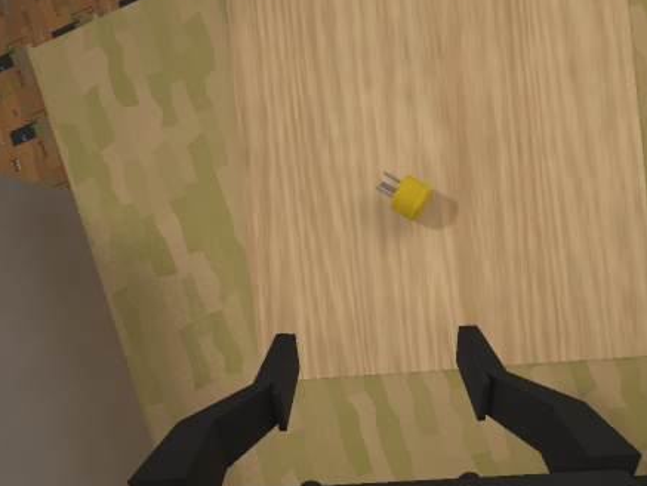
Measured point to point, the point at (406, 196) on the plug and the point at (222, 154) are 172 millimeters apart.
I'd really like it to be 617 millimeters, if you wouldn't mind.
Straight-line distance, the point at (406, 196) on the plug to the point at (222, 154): 172 millimeters.
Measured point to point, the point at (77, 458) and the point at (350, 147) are 542 millimeters apart.
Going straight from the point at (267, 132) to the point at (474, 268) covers 211 millimeters.
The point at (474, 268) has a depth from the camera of 302 millimeters.
